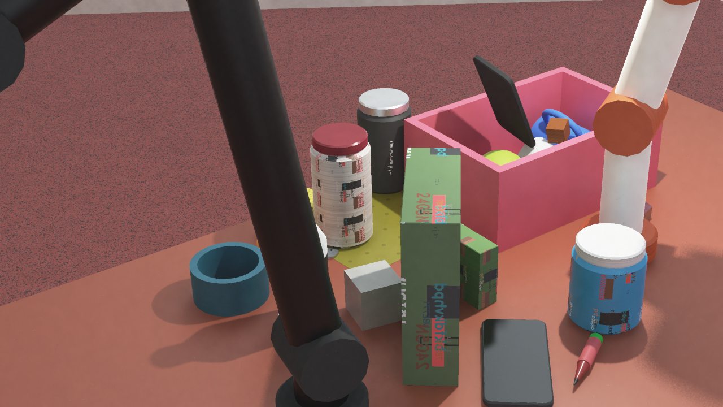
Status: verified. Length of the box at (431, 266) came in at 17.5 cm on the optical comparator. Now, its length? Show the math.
True size ≈ 17.5 cm (as stated)
No estimate is needed, so the answer is 17.5 cm.
